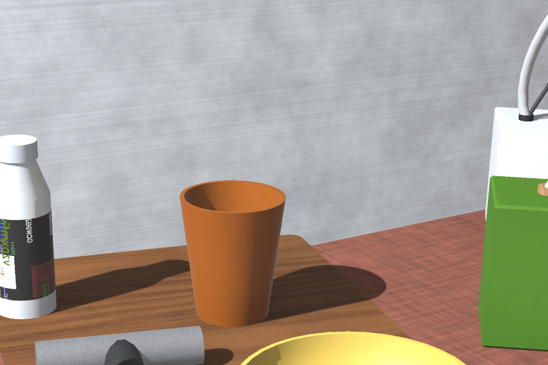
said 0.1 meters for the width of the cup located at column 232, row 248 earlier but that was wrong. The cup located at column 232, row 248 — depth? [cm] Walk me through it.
Actual size ≈ 6.4 cm
Opposite edges: (188, 253), (276, 253)
Size in the image = 276 − 188 = 88 px
Focal length ≈ 1130 px
Depth = focal length × actual size ÷ size in the image = 1130 × 6.4 ÷ 88 = 82.2 cm
